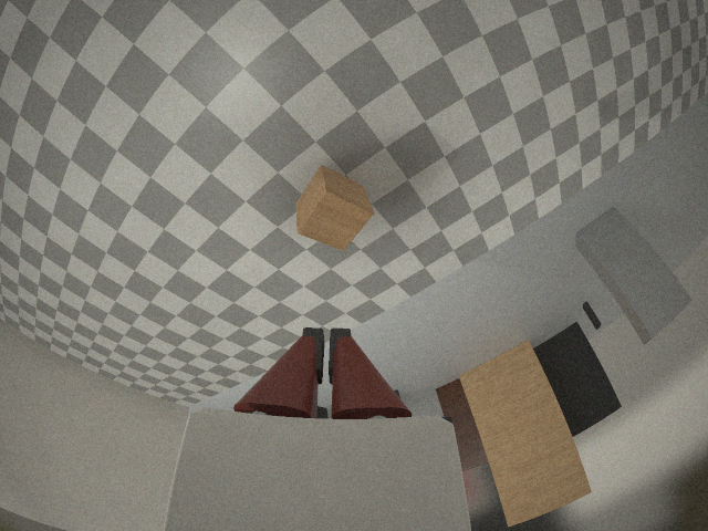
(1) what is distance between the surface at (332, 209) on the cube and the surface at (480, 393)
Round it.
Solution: 107 inches
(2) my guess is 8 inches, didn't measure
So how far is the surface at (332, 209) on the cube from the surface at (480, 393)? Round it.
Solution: 107 inches
